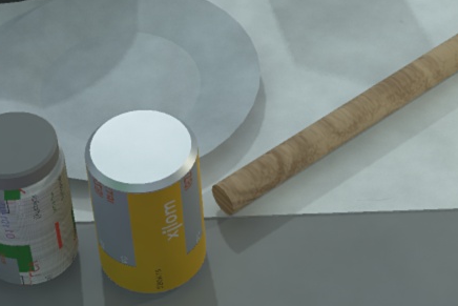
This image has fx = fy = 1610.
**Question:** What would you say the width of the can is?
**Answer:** 7.2 cm

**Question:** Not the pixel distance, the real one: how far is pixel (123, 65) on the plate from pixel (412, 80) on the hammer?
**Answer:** 22.7 cm

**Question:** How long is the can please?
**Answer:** 12.6 cm

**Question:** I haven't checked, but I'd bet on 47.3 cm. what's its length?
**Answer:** 12.6 cm

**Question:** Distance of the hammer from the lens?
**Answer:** 121.1 cm

